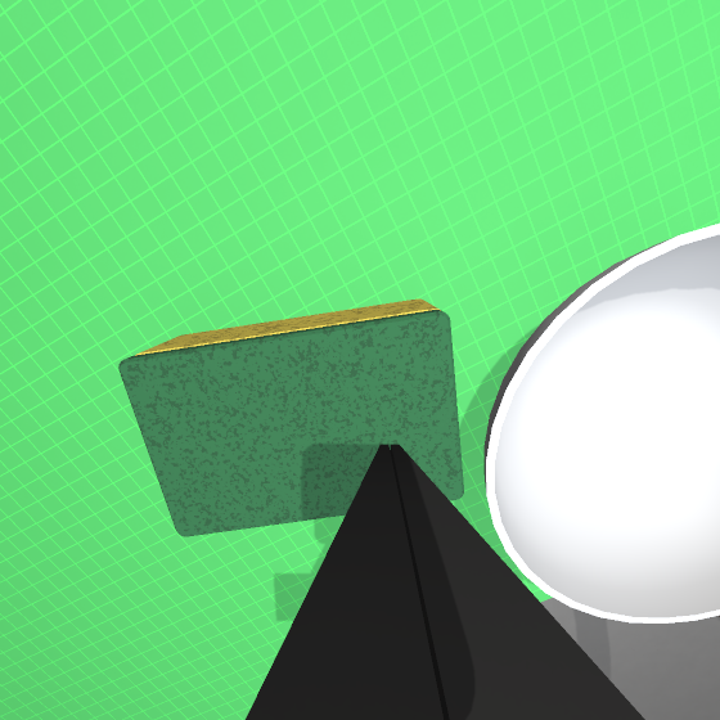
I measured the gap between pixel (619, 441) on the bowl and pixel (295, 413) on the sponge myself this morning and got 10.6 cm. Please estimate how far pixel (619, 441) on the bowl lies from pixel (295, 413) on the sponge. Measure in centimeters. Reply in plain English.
The segment joining pixel (619, 441) on the bowl and pixel (295, 413) on the sponge has a length of 10.6 cm.
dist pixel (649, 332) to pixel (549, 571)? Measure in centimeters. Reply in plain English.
The 3D distance between pixel (649, 332) and pixel (549, 571) comes to 7.6 cm.
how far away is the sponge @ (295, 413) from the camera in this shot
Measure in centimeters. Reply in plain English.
The camera depth at the sponge @ (295, 413) is 8.3 cm.
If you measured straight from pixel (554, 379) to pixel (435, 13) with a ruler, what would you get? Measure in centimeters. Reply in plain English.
Pixel (554, 379) and pixel (435, 13) are 10.2 cm apart.
